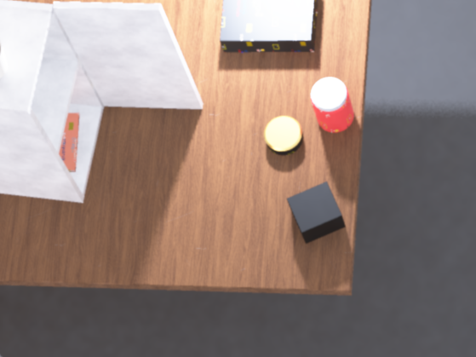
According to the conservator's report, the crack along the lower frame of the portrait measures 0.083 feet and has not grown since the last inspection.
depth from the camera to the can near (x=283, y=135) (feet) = 16.3
